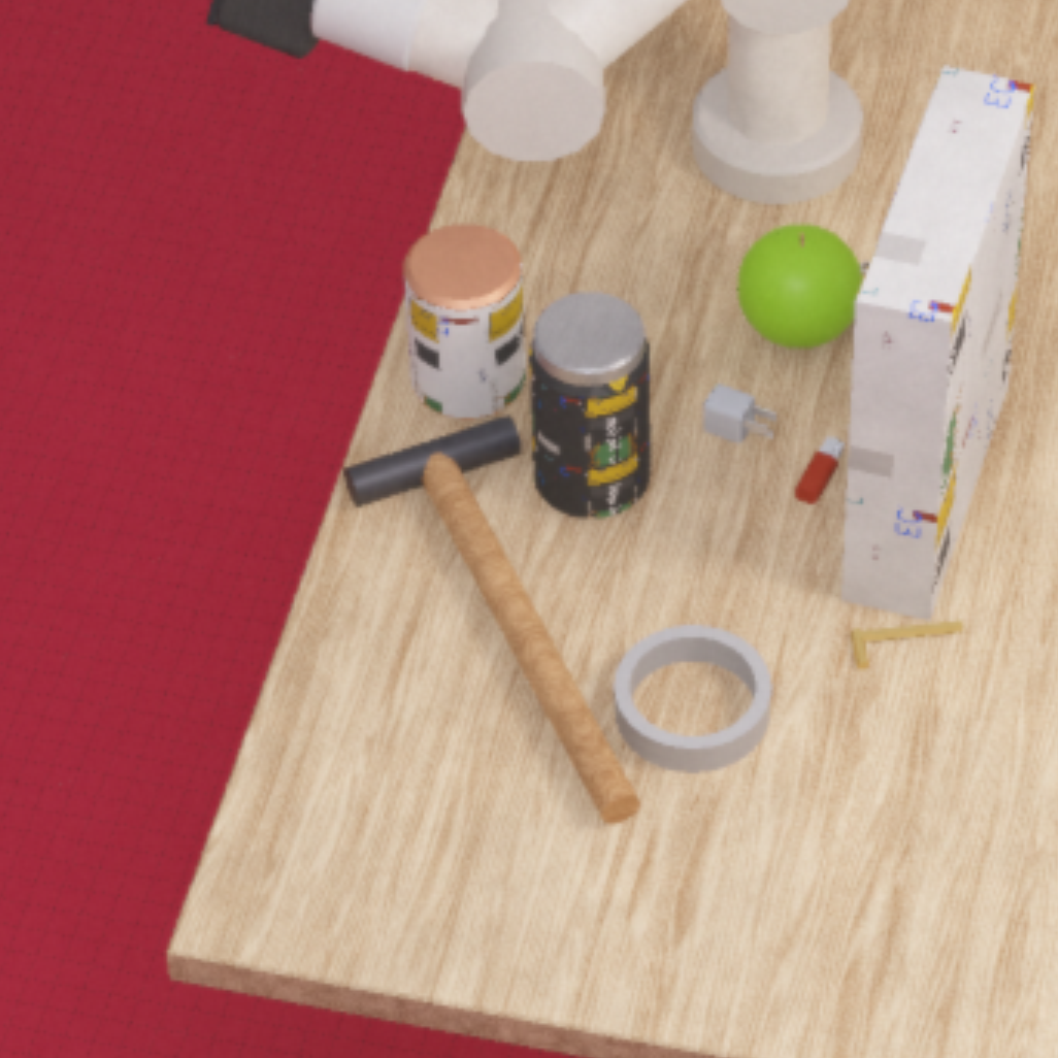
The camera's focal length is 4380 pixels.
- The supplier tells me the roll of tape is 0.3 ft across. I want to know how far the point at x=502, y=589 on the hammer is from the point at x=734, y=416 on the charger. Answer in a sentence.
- I get 0.7 ft.
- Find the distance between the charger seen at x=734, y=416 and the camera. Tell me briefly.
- Depth: 9.2 ft.
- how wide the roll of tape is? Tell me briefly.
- 0.3 ft wide.
